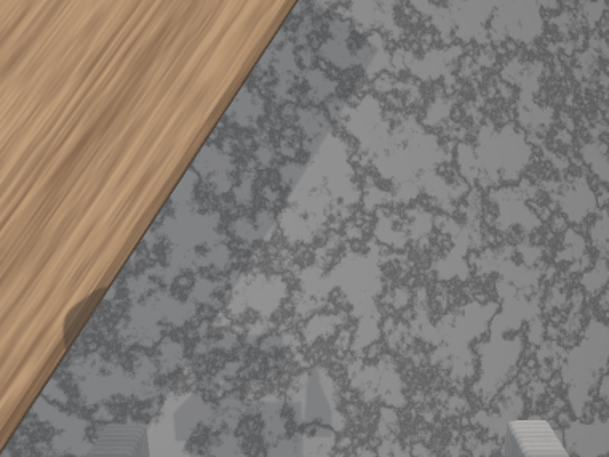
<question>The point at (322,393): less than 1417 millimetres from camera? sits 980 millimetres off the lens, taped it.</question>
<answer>yes</answer>
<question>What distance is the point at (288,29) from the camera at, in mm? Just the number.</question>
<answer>1016</answer>
